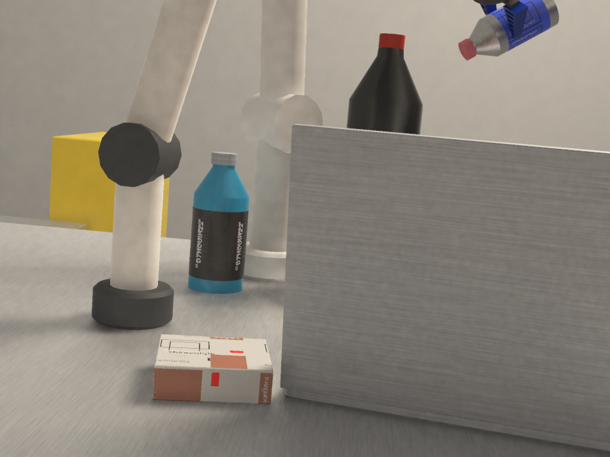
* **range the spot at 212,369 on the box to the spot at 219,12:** 382 centimetres
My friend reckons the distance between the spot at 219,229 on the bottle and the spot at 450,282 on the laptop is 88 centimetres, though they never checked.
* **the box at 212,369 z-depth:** 61.5 centimetres
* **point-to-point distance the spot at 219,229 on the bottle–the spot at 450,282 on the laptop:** 41.9 centimetres
